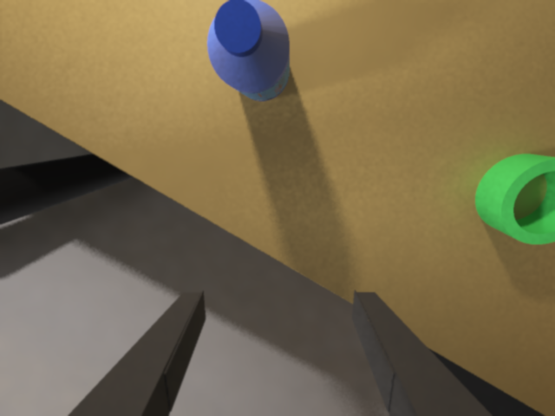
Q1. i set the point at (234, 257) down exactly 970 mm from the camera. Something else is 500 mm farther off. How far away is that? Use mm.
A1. 1470 mm

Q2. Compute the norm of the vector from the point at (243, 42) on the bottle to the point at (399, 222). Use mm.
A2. 306 mm

